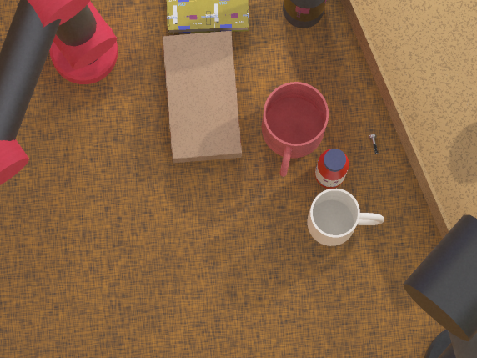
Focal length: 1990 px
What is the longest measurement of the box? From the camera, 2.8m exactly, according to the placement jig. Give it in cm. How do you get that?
Depth ≈ 280.0 cm (as stated)
Endpoints: (197, 33), (207, 159)
Apparent span = sqrt((207 - 197)^2 + (159 - 33)^2) = 126 px
Physical span = depth * apparent span / focal length = 280.0 * 126 / 1990 = 17.7 cm
